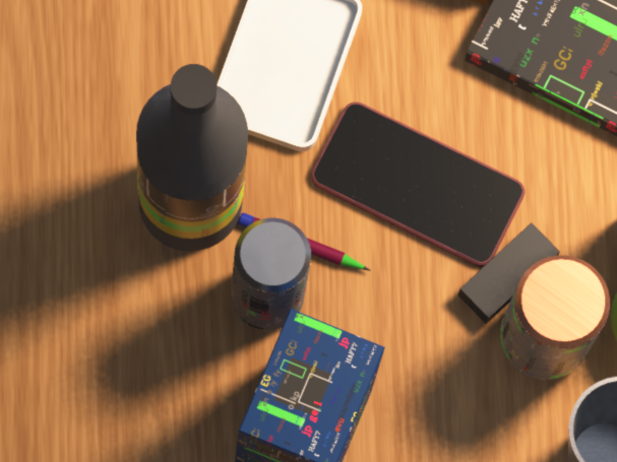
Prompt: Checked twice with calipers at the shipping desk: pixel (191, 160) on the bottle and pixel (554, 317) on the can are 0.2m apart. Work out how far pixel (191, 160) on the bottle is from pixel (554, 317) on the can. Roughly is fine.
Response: 0.2m

